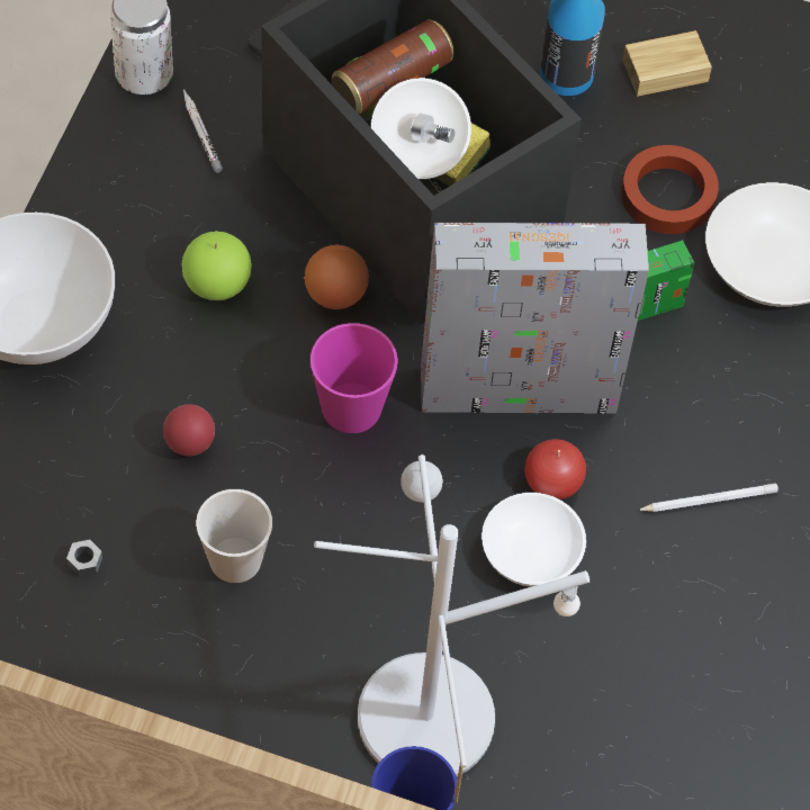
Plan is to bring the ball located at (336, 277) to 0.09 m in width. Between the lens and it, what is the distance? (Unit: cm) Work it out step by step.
Physical size ≈ 6.9 cm
Endpoints: (305, 277), (368, 277)
Apparent size = 368 - 305 = 63 px
Focal length ≈ 2570 px
Depth = focal length * physical size / apparent size = 2570 * 6.9 / 63 = 281.5 cm
